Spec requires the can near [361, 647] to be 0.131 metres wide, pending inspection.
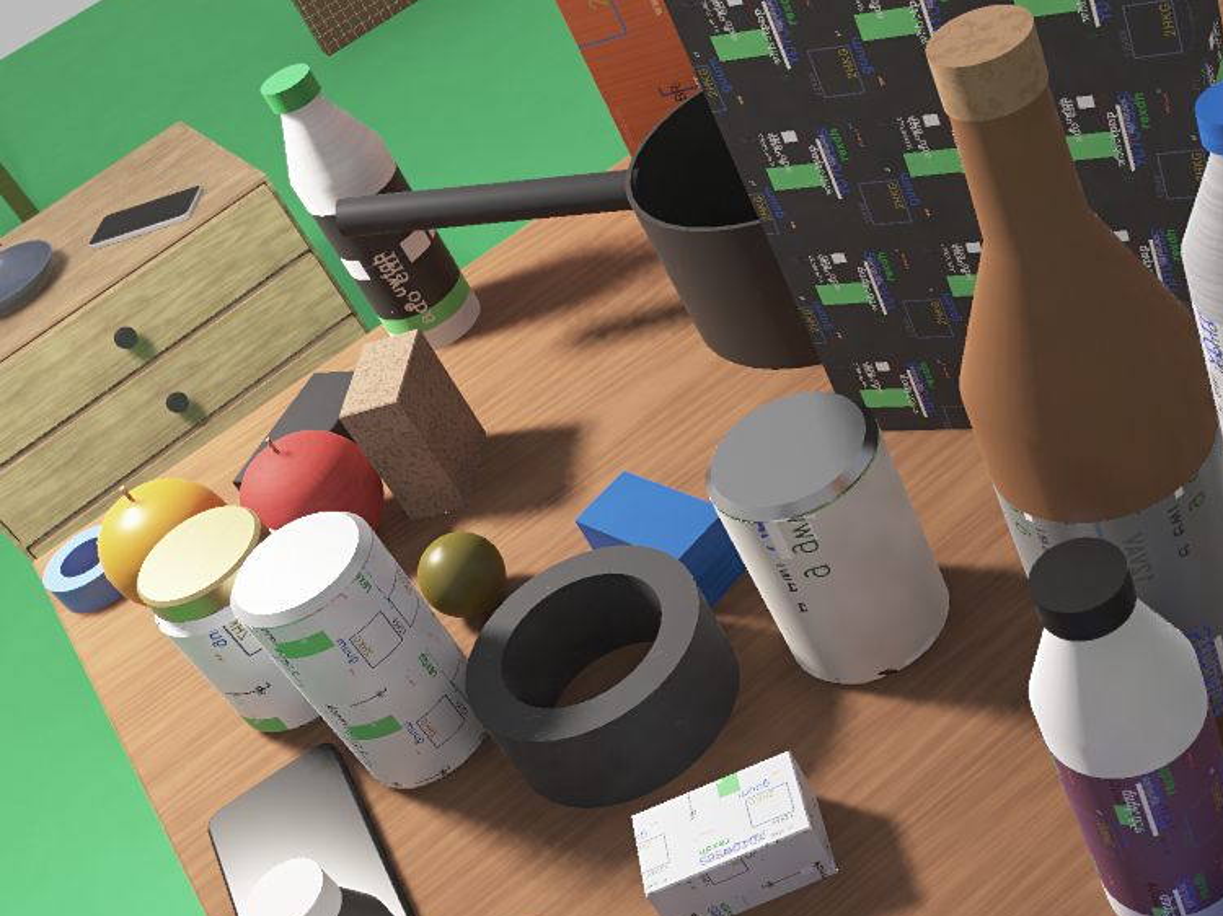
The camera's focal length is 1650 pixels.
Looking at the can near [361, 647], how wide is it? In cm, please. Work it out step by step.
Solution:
Depth: about 71.0 cm
Opposite edges: (309, 699), (423, 600)
Apparent size = sqrt((423 - 309)^2 + (699 - 600)^2) = 151 px
Real size = depth * apparent size / focal length = 71.0 * 151 / 1650 = 6.5 cm
